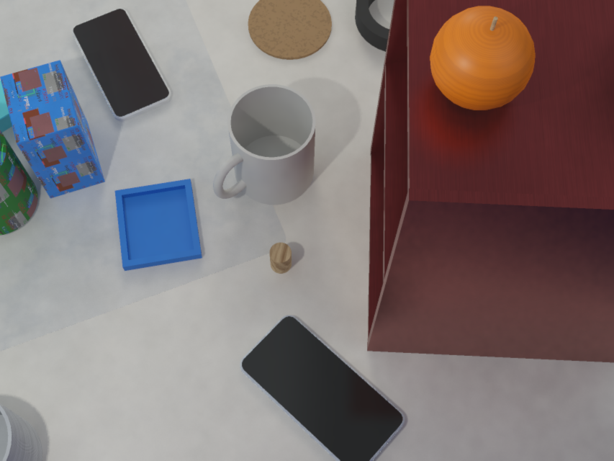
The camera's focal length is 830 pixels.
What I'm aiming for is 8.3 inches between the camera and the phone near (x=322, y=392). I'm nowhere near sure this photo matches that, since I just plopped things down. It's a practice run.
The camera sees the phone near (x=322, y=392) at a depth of 31.9 inches.
